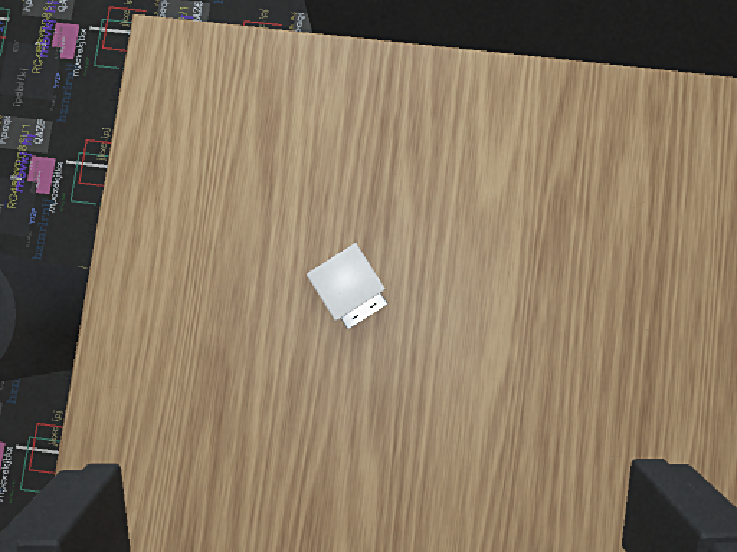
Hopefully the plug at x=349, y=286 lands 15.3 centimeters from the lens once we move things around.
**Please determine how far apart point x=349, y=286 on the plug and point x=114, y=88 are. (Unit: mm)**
926 millimeters

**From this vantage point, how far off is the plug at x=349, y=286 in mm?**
328 millimeters

